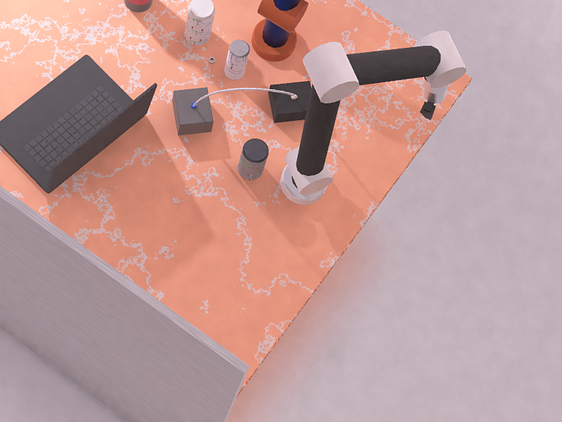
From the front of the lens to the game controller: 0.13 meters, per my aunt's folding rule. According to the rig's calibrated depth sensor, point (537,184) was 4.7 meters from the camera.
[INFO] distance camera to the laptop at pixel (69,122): 3.81 meters
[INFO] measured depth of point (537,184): 4.7 meters
